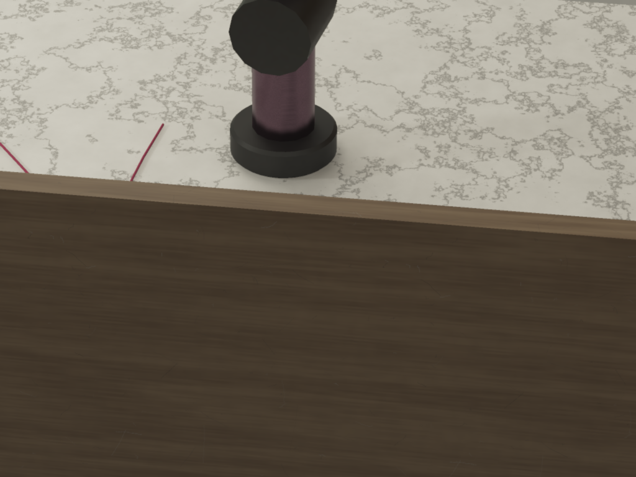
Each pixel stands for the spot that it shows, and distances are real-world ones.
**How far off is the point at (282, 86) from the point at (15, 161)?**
0.3m

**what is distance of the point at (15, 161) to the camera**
2.3m

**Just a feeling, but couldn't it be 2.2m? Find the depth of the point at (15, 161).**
2.3m

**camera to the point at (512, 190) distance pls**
2.3m

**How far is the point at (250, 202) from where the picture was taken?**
1.3m

